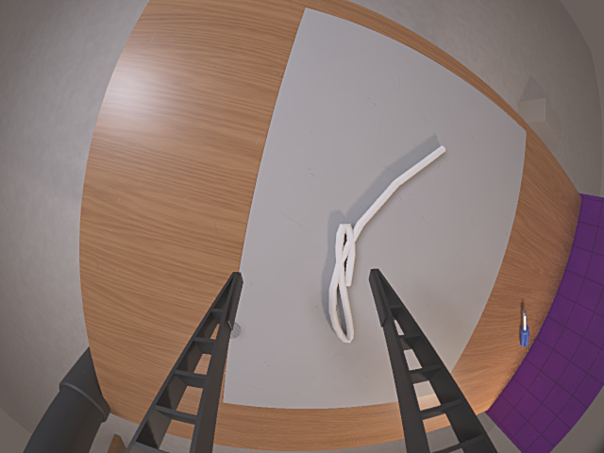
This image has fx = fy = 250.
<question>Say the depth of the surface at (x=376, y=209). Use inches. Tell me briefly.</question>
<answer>8 inches from the camera.</answer>
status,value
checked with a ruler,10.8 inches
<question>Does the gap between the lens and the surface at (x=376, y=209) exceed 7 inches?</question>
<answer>Yes.</answer>
